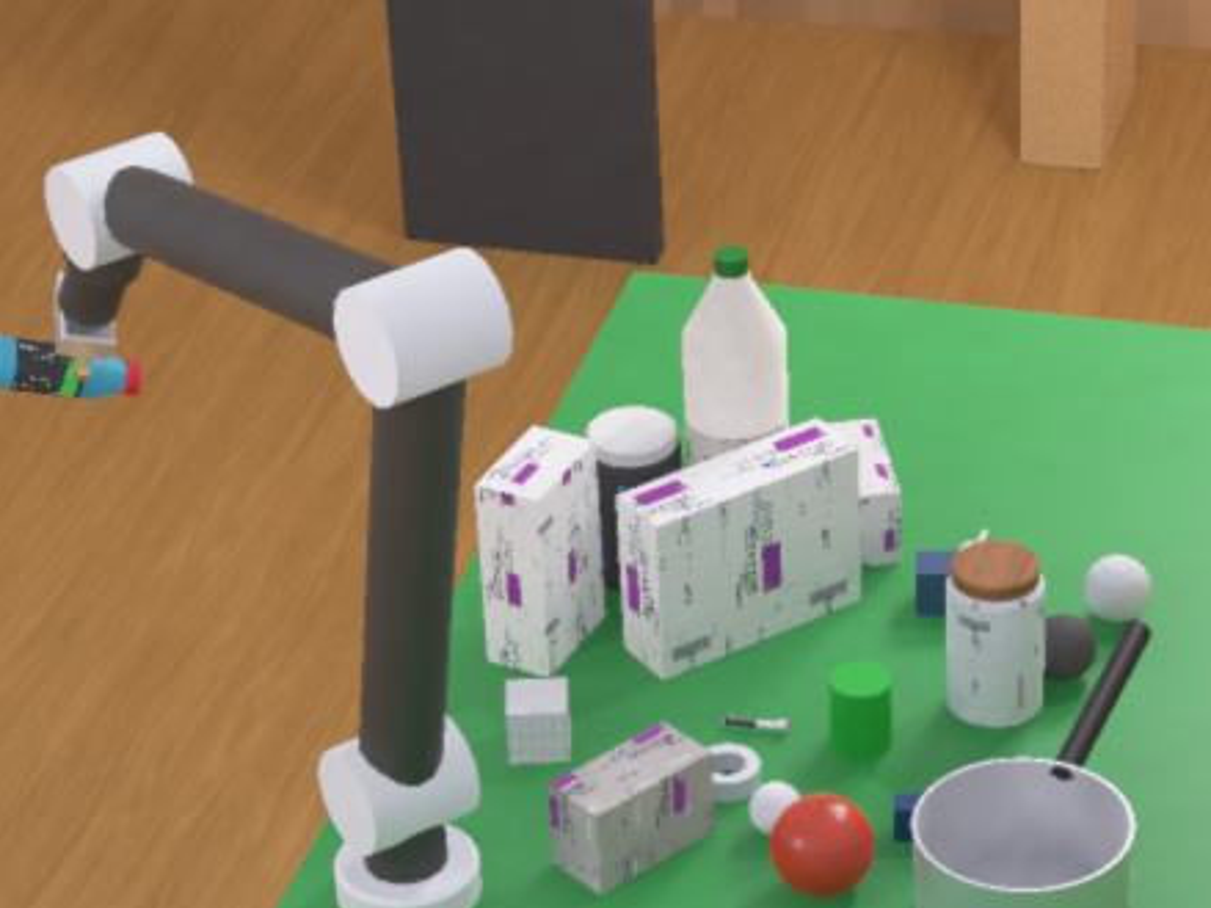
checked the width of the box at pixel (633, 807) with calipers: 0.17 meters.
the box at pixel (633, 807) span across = 0.17 meters
